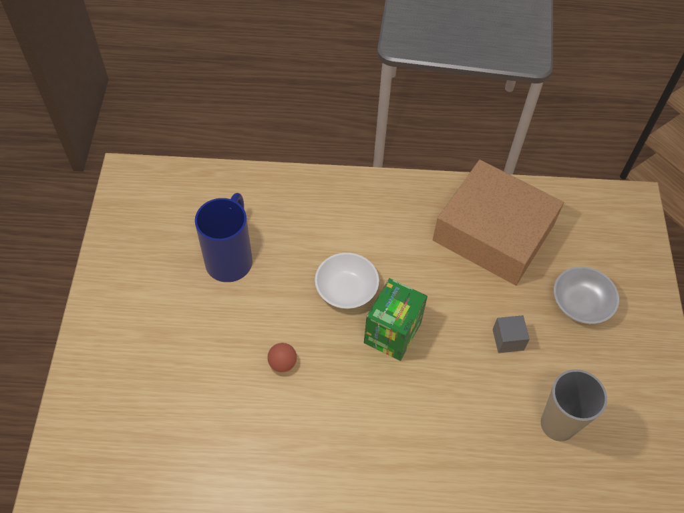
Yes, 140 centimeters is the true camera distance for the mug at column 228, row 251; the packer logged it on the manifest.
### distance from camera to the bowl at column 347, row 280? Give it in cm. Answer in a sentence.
Relative to the camera, the bowl at column 347, row 280 sits at a depth of 149 centimeters.

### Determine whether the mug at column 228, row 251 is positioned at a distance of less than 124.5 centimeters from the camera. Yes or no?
No.

